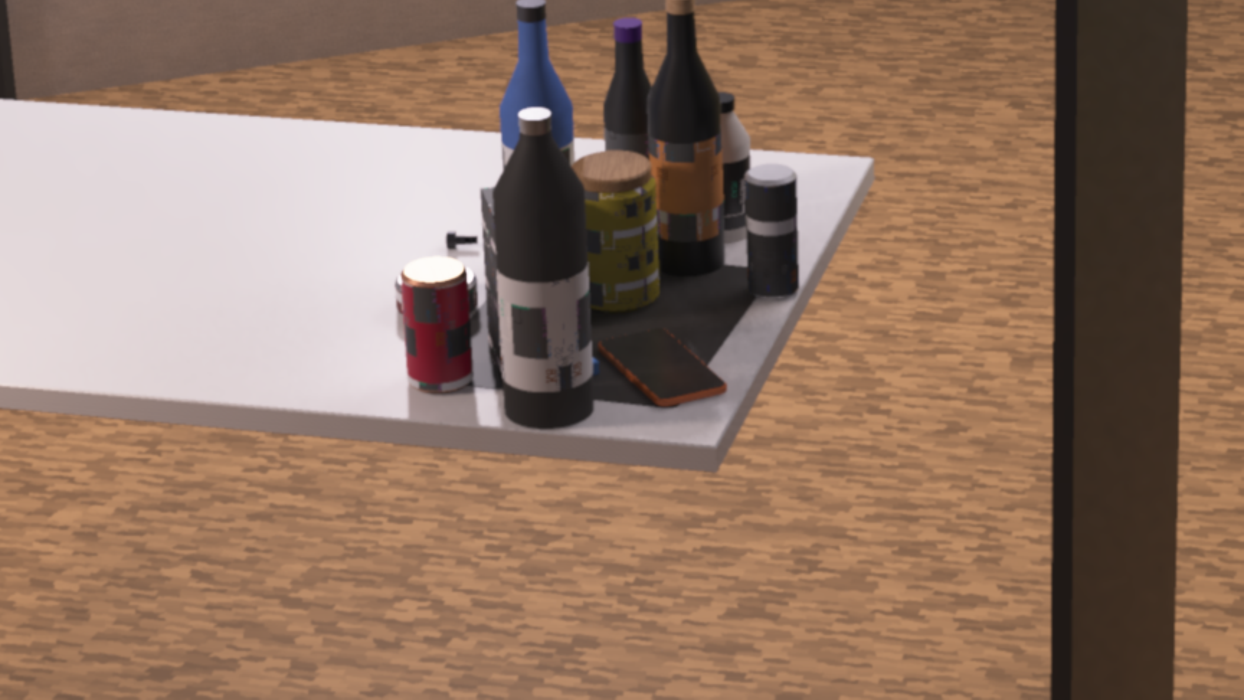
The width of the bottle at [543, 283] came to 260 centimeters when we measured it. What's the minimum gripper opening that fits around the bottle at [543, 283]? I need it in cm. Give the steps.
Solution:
260 centimeters can't be right, so I'll go by the picture.
Depth ~ 379.6 cm
Endpoints: (498, 271), (587, 266)
Size in pixels = sqrt((587 - 498)**2 + (271 - 266)**2) = 89 px
Focal length ~ 3970 px
Physical size = depth * size in pixels / focal length = 379.6 * 89 / 3970 = 8.5 cm
